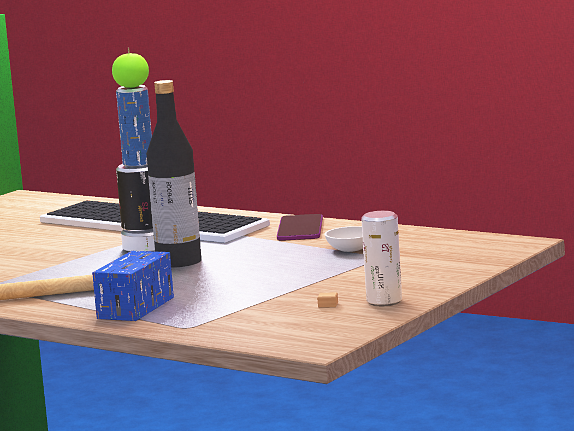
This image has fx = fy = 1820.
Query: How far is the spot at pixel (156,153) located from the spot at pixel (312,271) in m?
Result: 0.32
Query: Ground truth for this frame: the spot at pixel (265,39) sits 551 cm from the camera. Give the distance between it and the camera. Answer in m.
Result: 5.51
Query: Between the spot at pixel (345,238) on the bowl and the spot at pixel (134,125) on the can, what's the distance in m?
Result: 0.41
